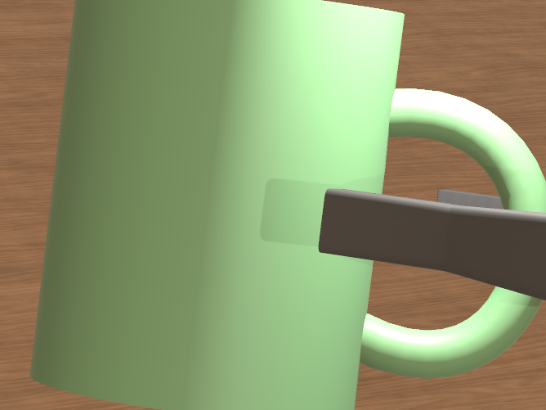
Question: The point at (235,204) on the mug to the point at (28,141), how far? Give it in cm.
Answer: 300

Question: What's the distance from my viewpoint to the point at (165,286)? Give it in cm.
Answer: 56.5

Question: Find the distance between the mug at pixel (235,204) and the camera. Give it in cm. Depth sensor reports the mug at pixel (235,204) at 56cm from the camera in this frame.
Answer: 56

